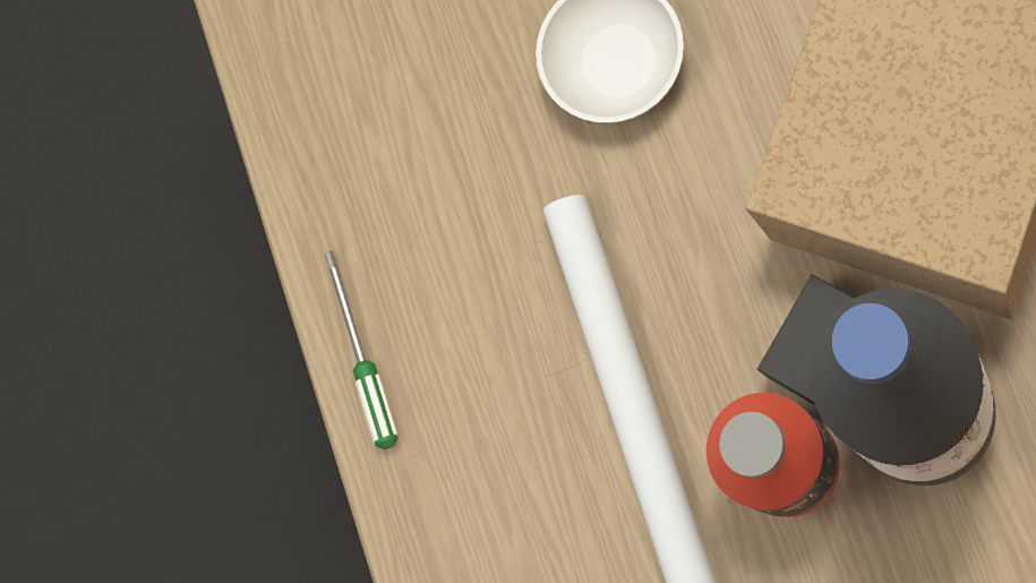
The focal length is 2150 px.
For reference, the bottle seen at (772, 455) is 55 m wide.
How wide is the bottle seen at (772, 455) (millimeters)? That 55 m doesn't fit this picture. I'd estimate 55mm.
